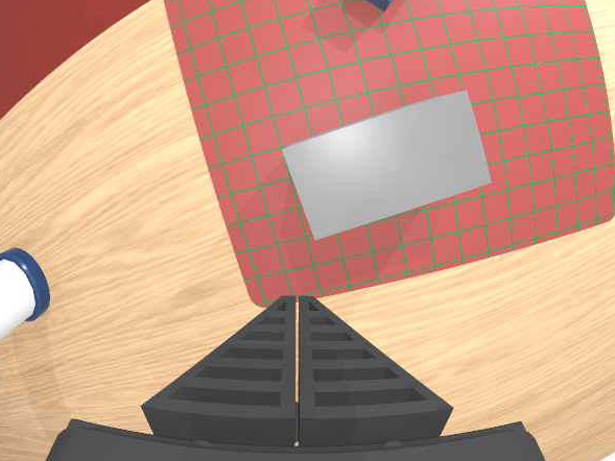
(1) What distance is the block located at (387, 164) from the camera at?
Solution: 7.7 in
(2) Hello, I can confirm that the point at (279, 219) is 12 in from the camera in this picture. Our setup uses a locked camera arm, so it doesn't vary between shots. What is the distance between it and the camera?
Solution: 12 in
